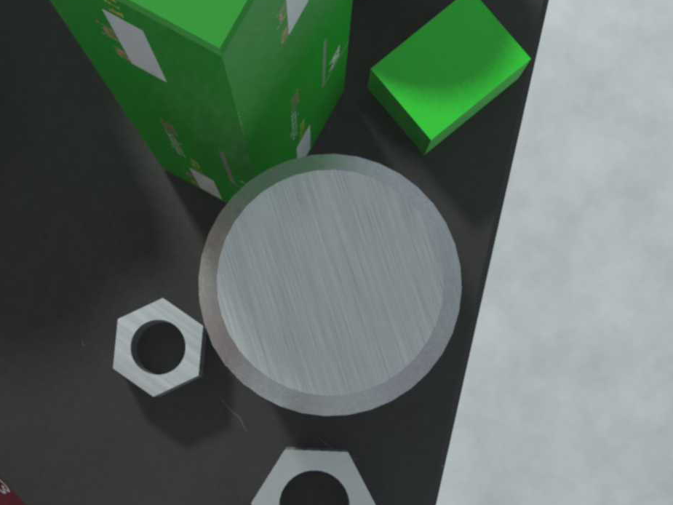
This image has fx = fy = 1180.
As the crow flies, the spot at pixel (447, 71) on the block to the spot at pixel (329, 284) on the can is 139 mm.
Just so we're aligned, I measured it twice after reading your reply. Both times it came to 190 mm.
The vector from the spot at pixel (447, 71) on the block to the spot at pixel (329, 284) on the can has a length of 190 mm.
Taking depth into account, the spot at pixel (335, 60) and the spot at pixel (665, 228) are 1010 mm apart.
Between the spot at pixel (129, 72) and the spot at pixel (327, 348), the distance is 94 mm.
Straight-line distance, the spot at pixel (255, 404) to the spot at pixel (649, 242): 957 mm.
